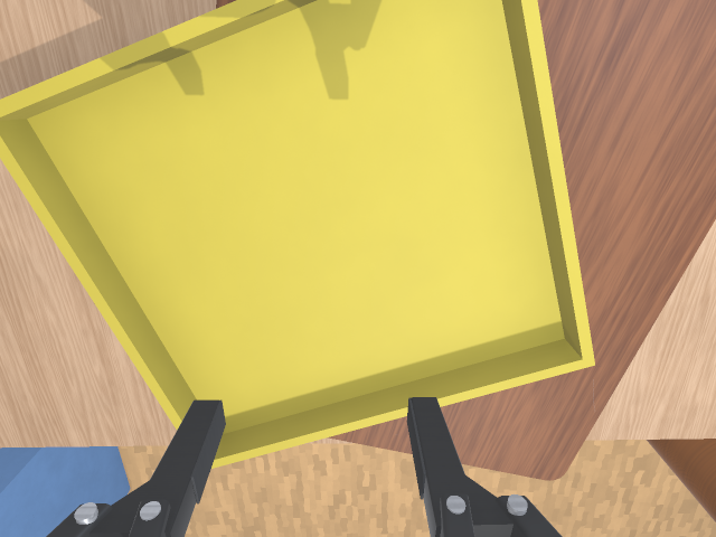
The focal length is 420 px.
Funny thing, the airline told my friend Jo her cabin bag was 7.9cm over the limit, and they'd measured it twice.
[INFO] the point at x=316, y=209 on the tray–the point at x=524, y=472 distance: 27.7cm
